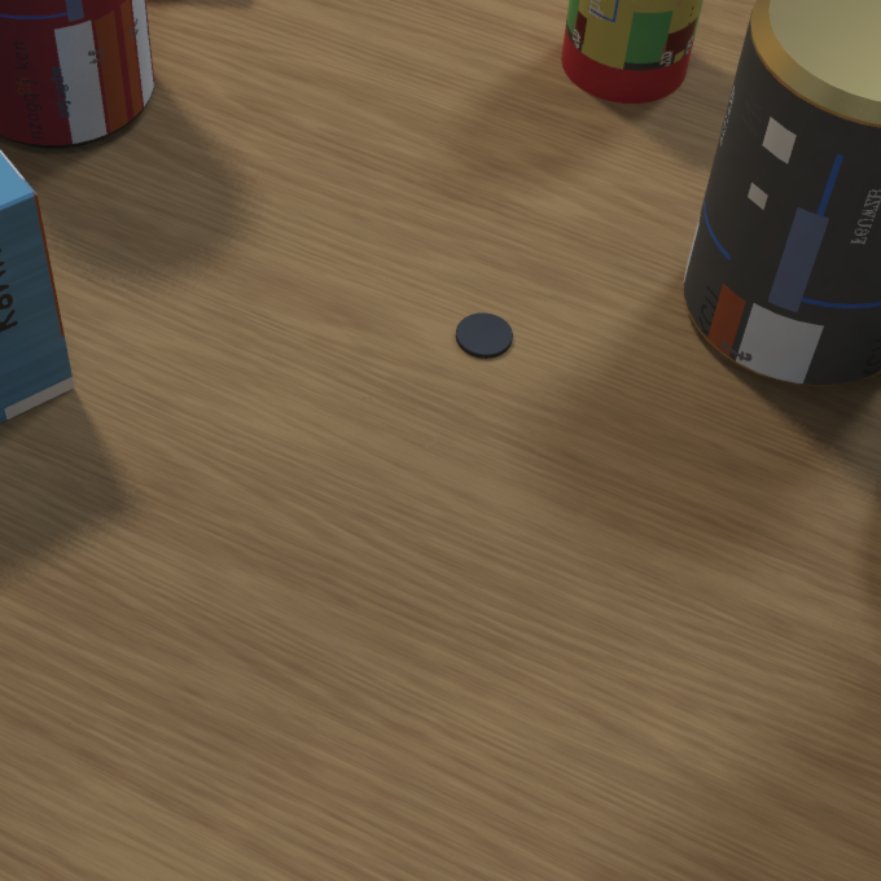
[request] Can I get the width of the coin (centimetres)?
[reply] 1.8
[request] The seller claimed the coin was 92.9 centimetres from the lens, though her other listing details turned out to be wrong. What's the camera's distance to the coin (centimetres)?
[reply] 50
